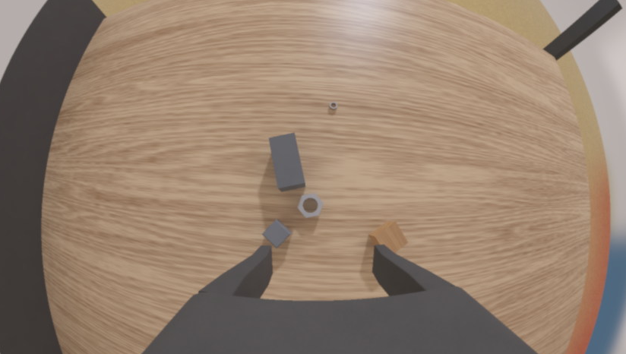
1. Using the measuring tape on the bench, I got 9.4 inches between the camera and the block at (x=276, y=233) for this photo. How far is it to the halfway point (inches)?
4.7 inches
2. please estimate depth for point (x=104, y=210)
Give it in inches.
Approximately 10.1 inches
